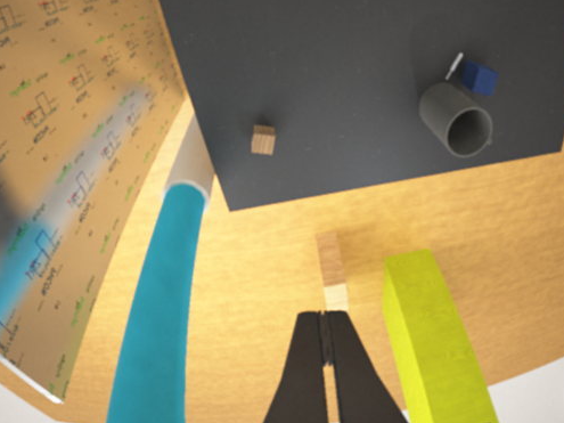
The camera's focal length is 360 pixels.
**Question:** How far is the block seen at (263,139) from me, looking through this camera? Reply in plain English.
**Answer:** Looks like 54cm.

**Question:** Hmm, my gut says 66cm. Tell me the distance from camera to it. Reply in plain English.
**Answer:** About 54cm.

